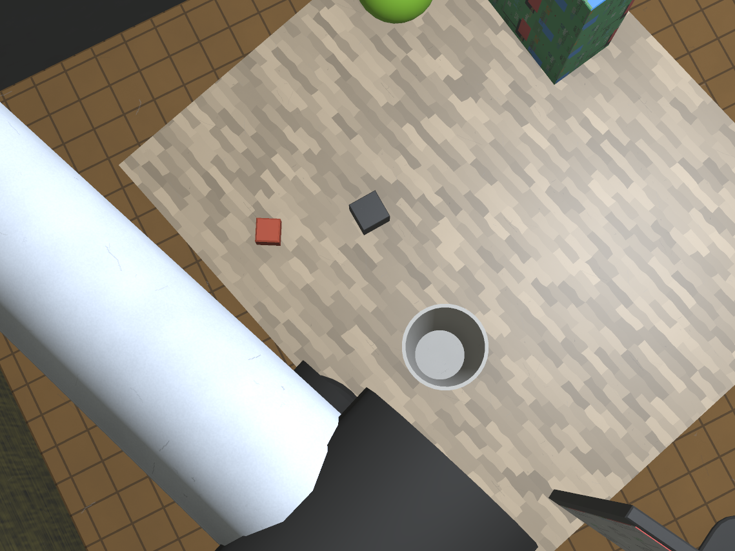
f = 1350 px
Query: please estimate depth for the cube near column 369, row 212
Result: Around 1164 mm.
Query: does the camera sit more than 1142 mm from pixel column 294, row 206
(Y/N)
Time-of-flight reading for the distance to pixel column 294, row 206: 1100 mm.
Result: N
